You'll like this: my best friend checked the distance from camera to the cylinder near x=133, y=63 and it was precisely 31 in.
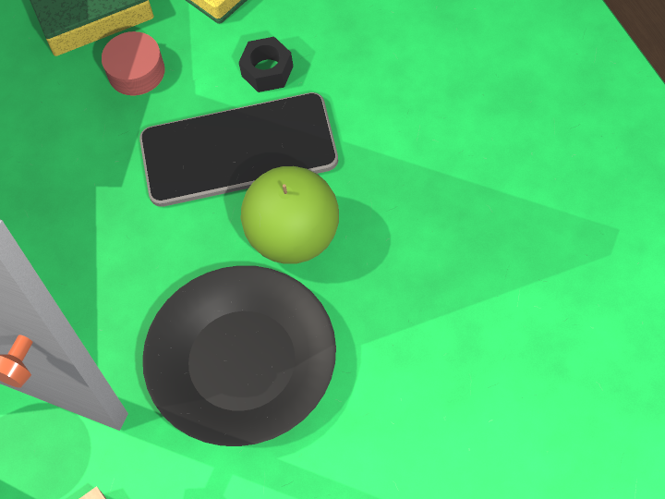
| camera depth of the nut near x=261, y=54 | 31 in |
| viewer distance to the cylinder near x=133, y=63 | 31 in |
